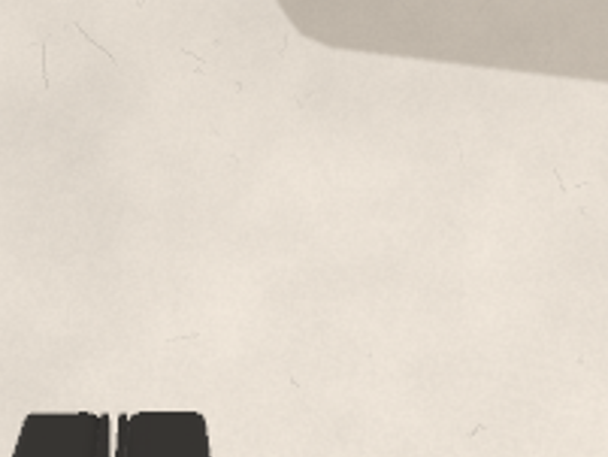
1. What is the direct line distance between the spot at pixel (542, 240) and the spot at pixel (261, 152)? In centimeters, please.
5.2 cm
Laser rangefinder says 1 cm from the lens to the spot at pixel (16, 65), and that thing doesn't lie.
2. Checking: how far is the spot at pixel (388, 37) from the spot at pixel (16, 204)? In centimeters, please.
7.6 cm
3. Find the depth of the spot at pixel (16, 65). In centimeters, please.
Roughly 26.1 cm. The 1 cm figure must have the wrong number or unit.
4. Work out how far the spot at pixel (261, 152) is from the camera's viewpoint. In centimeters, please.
25.1 cm
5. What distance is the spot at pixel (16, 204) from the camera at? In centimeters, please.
25.1 cm
